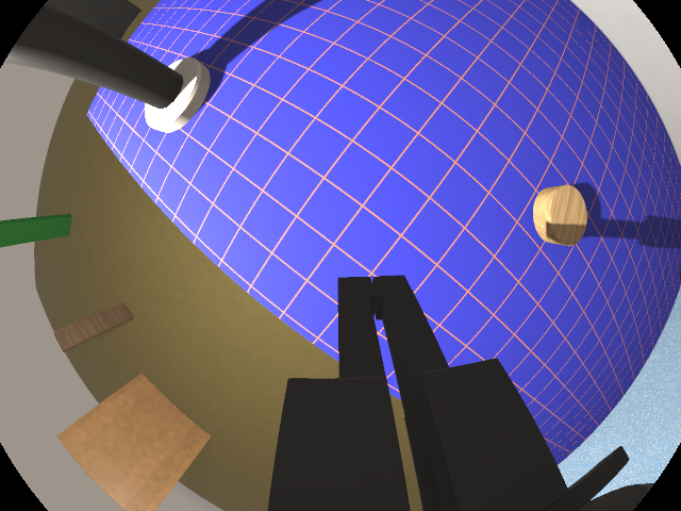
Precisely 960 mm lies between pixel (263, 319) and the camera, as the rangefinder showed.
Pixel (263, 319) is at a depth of 960 mm.
